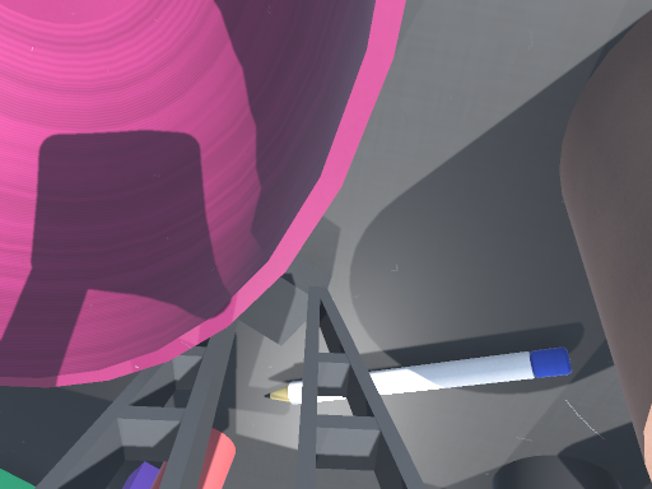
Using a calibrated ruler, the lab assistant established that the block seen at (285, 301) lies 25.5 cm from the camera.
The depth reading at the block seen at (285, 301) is 25.5 cm.
